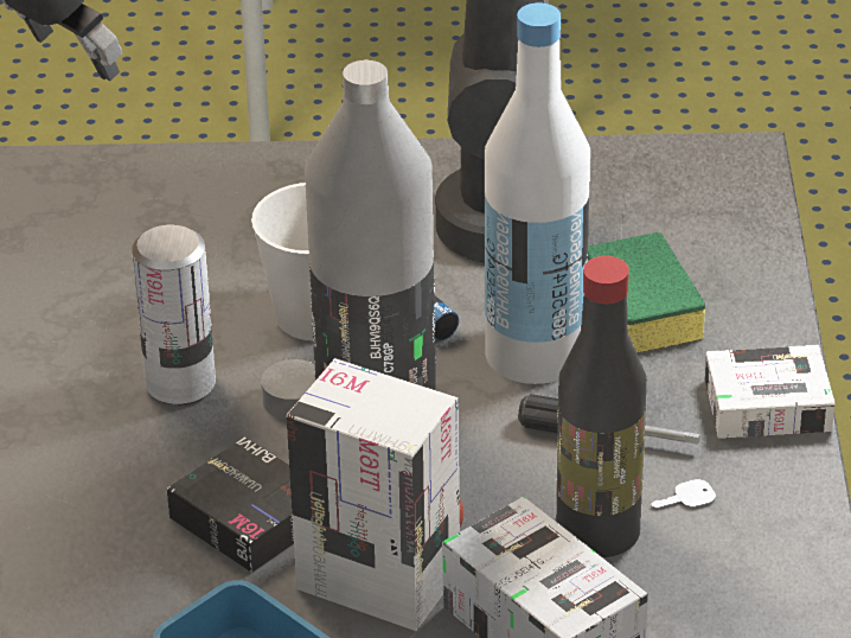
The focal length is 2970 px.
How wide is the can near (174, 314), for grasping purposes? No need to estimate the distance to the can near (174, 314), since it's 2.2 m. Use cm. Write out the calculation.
Depth ≈ 220.0 cm (as stated)
Opposite edges: (139, 318), (209, 311)
Span in the image = √((209 − 139)² + (318 − 311)²) = 70 px
True span = depth × span in the image / focal length = 220.0 × 70 / 2970 = 5.2 cm
